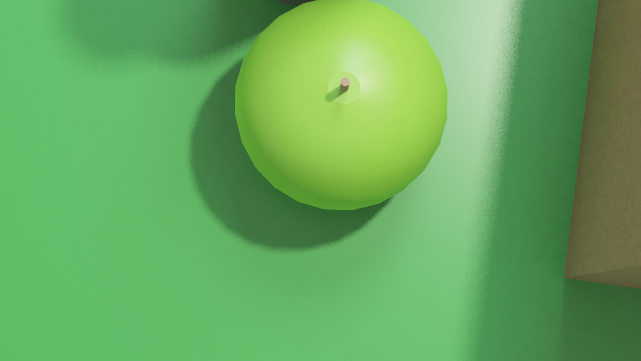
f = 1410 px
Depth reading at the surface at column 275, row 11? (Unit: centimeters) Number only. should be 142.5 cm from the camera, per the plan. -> 47.3
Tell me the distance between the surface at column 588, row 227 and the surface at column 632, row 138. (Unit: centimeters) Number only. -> 5.1
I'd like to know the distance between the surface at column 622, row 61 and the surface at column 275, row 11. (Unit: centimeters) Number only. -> 12
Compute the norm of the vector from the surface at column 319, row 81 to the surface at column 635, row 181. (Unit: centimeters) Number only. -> 9.5
